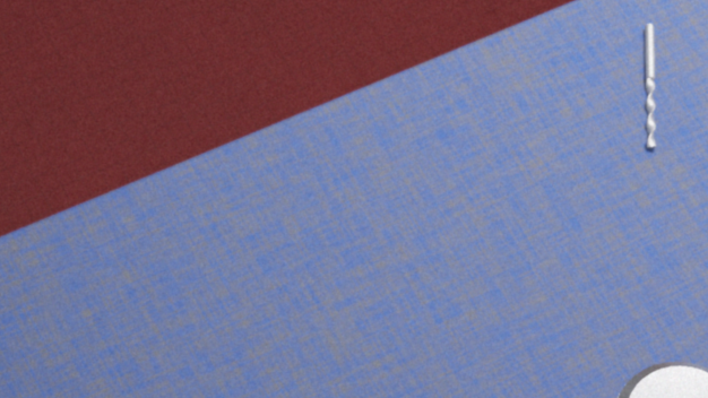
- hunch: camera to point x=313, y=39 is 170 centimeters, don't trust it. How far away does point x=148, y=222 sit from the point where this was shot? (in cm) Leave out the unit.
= 111
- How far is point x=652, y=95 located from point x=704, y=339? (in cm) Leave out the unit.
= 12.4
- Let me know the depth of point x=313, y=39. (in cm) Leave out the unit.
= 202.3
